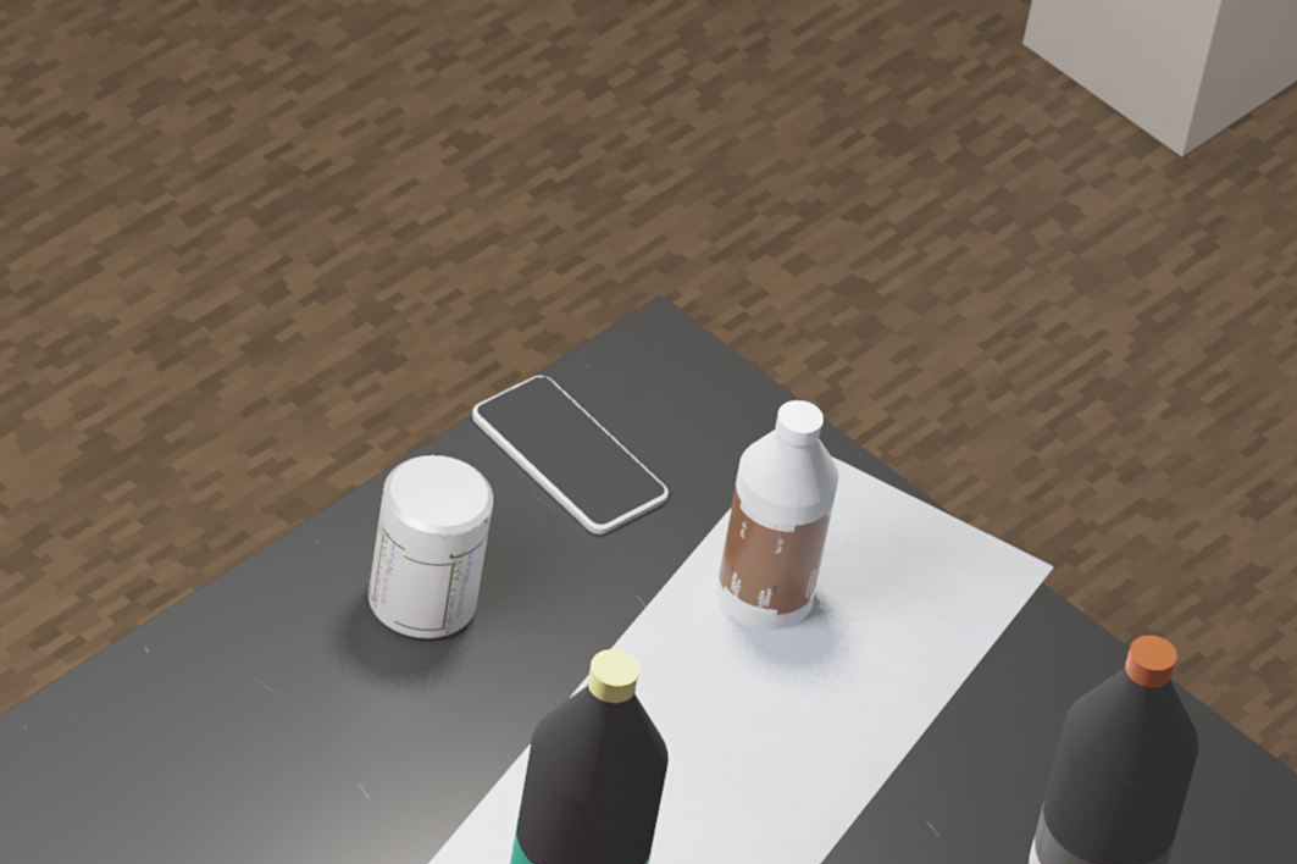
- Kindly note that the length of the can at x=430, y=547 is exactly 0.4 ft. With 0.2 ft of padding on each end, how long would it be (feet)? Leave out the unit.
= 0.8
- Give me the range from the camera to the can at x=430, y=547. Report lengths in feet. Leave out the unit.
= 14.7
